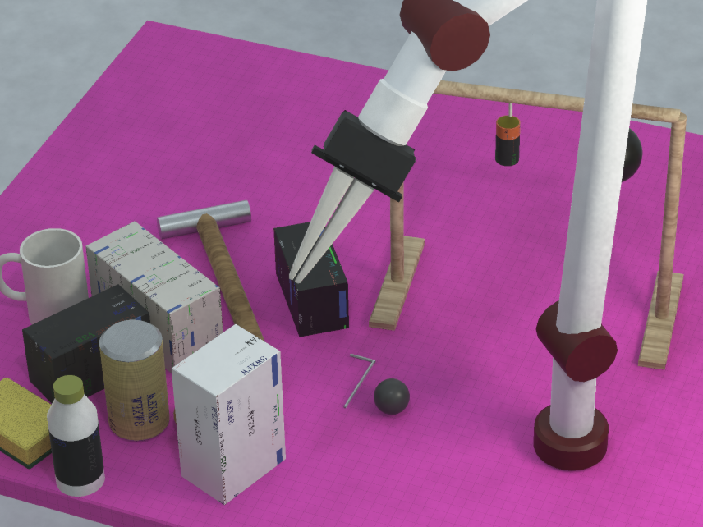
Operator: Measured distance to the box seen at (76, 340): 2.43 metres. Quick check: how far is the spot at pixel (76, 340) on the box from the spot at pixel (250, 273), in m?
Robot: 0.28
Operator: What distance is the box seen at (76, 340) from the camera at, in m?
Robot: 2.43
